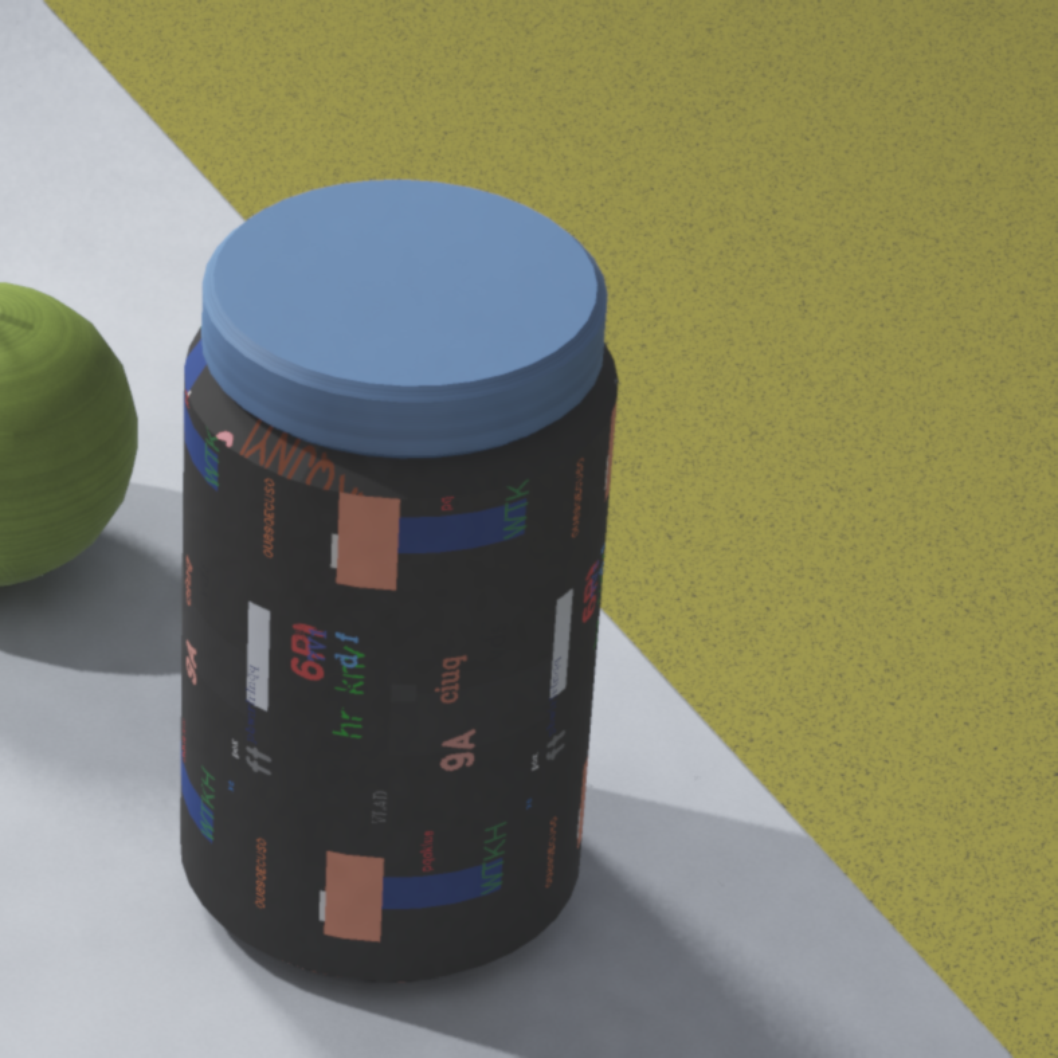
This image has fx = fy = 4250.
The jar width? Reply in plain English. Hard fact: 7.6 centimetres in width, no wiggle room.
Width-wise, the jar comes in at 7.6 centimetres.
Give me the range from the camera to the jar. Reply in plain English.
In camera coordinates, the jar has a depth of 74.3 centimetres.
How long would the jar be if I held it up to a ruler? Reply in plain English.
The true length of the jar, not its pixel size, is 15 centimetres.
